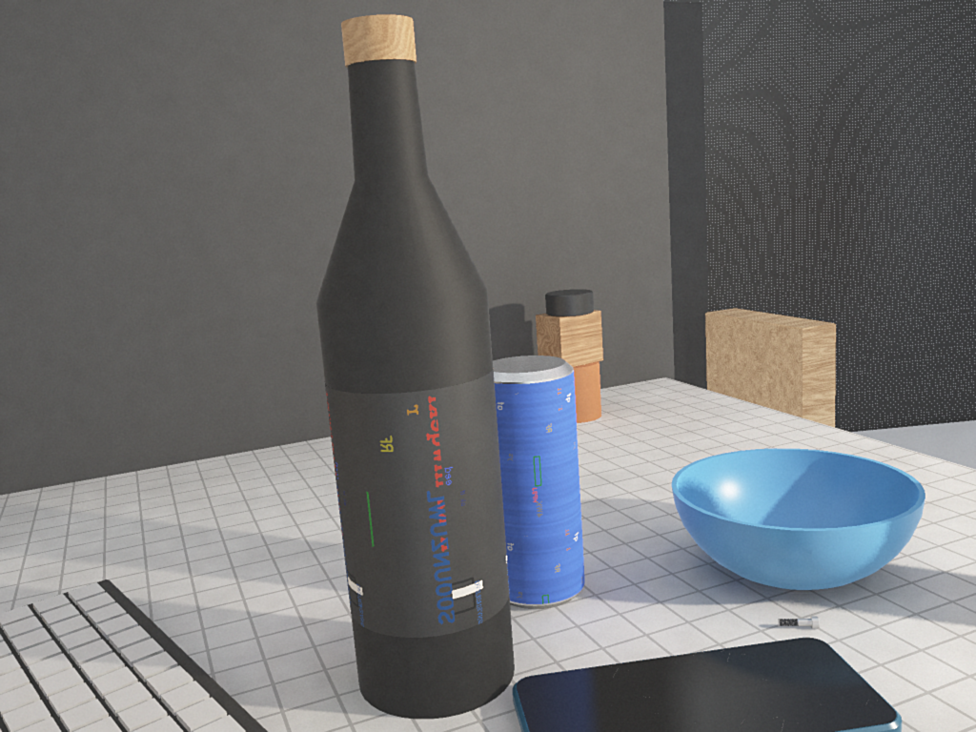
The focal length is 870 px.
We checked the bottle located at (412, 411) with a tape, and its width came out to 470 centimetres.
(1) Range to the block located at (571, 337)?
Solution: 83.1 centimetres.
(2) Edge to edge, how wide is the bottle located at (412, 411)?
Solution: That 470 centimetres doesn't fit this picture. I'd estimate 7.2 centimetres.
